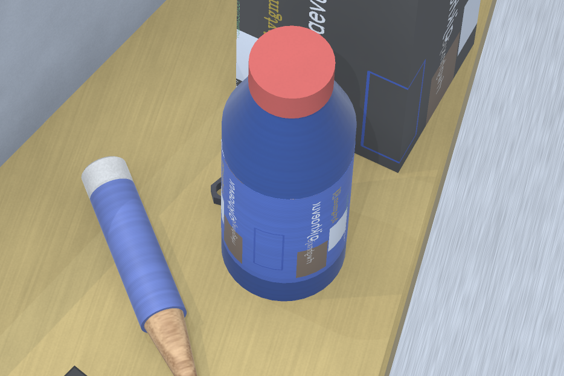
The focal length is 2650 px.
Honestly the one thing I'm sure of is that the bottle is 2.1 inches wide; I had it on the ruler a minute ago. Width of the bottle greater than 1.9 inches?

Yes

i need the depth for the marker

Around 44.3 inches

